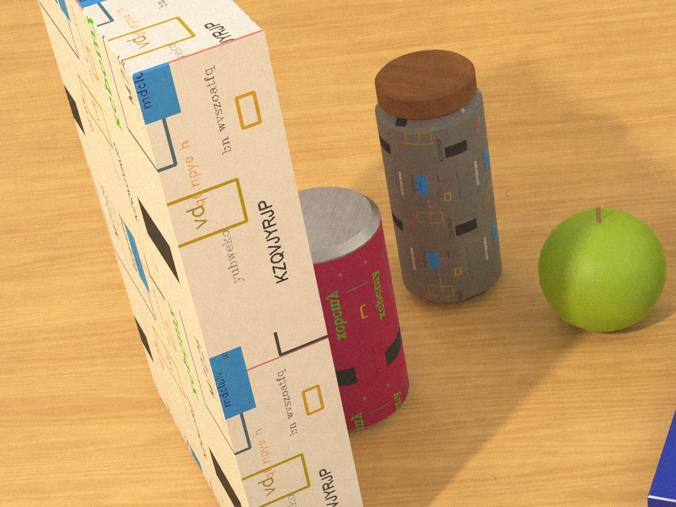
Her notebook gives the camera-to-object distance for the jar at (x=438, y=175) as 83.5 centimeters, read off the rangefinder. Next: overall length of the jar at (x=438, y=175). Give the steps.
Depth = 83.5 cm (as stated)
Opposite edges: (422, 51), (452, 303)
Size in pixels = √((452 − 422)² + (303 − 51)²) = 254 px
Focal length ≈ 1450 px
Real size = depth × size in pixels / focal length = 83.5 × 254 / 1450 = 14.6 cm
